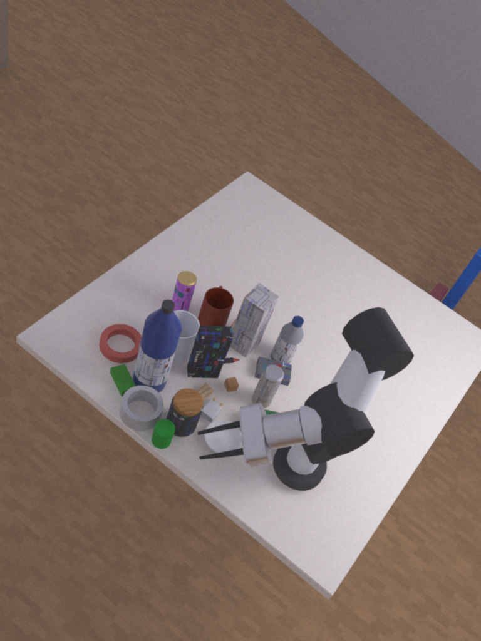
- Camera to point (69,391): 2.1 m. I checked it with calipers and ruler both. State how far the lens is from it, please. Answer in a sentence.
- The depth is 2.1 m.
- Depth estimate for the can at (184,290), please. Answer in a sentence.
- The depth is 1.5 m.
